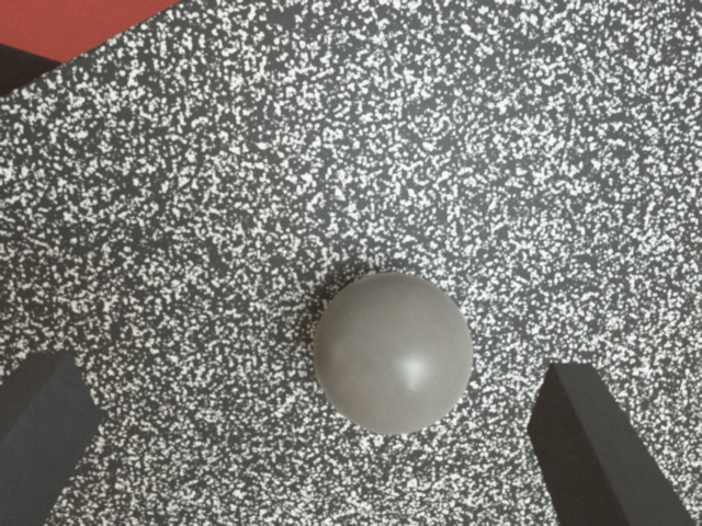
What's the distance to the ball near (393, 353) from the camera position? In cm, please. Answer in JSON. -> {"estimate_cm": 16.9}
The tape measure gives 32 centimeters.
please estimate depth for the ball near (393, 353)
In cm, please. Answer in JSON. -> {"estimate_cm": 32}
